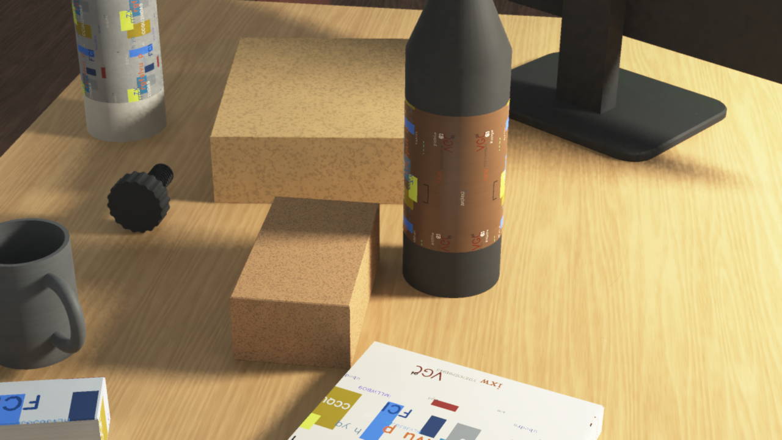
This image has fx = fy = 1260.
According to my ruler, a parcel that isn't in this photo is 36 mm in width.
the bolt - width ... 51 mm
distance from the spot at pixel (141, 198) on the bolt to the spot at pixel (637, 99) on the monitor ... 520 mm
